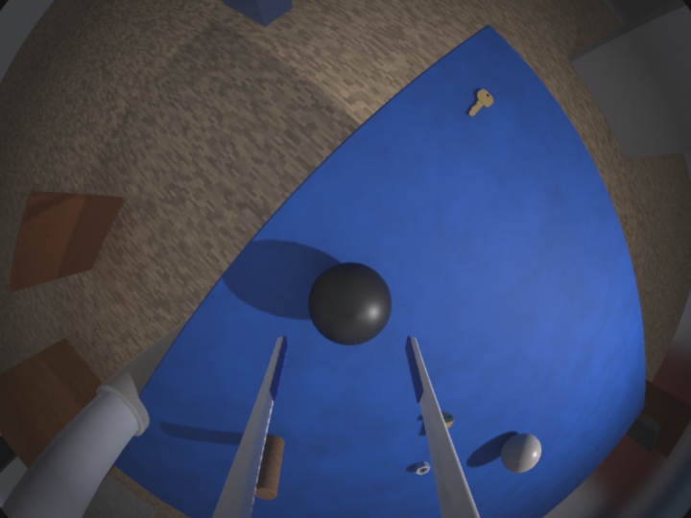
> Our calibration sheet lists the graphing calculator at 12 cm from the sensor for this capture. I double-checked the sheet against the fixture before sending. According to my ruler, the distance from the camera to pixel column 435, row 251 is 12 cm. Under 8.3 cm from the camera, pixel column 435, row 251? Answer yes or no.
No.
